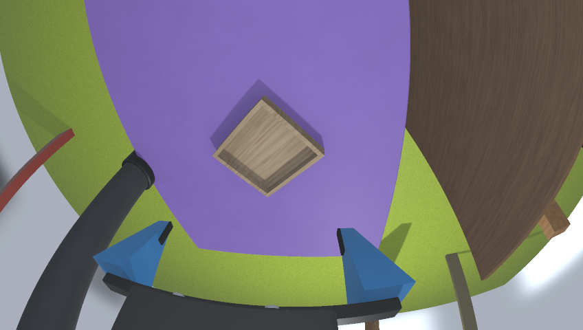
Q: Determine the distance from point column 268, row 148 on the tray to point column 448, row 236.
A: Approx. 85.8 inches.
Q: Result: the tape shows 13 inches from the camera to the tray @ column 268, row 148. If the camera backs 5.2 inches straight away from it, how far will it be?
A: 18.2 inches.
